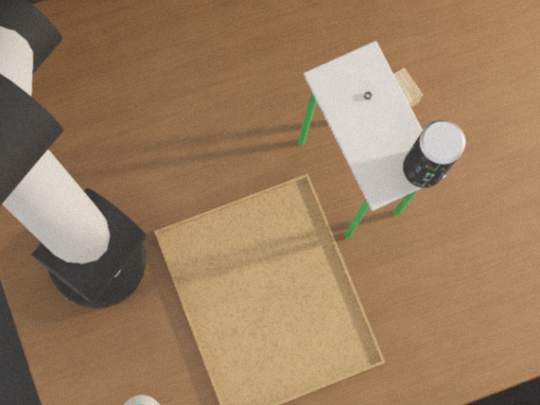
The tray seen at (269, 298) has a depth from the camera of 1.74 metres.
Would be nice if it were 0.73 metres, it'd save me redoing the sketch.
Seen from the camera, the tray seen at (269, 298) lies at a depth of 1.74 metres.
